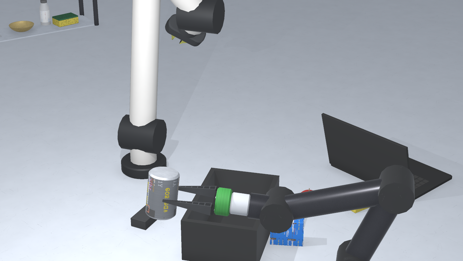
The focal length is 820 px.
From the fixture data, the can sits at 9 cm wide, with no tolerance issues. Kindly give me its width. 9 cm.
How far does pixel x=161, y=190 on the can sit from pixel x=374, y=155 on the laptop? 97 cm.
